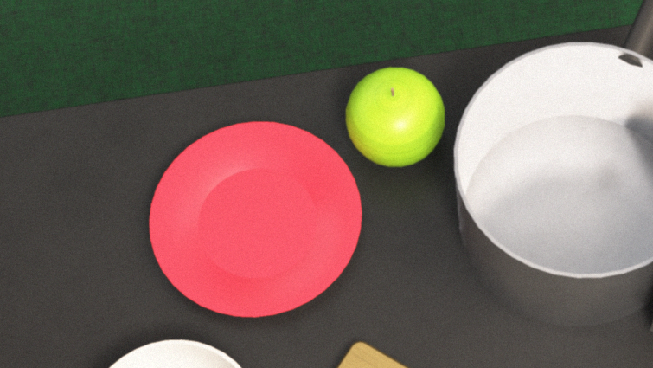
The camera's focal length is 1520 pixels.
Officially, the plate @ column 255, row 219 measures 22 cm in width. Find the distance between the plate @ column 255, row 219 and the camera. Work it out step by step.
Real size = 22.0 cm (from the question)
Edge pixels: (150, 219), (360, 219)
Size in the image = 360 - 150 = 210 px
Depth = focal length * real size / size in the image = 1520 * 22.0 / 210 = 159.2 cm
